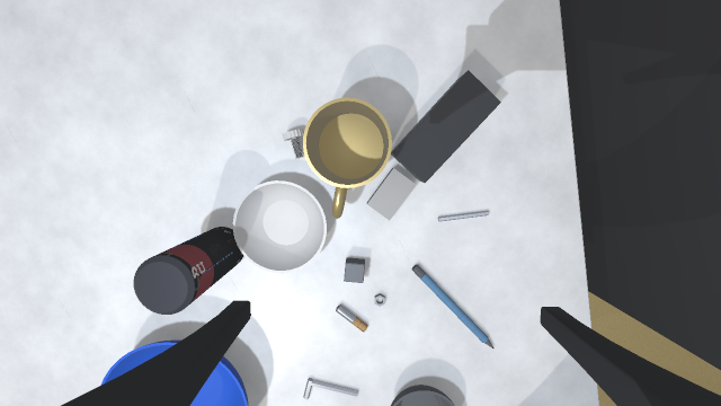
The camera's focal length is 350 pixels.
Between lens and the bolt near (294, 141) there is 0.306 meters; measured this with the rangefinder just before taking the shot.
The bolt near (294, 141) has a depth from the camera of 0.306 meters.
